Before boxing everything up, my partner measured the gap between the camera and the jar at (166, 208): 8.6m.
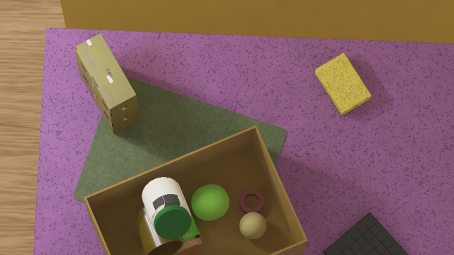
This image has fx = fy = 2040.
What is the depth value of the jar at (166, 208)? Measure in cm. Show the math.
Distance from the camera: about 860.0 cm (given)
No estimate is needed, so the answer is 860.0 cm.
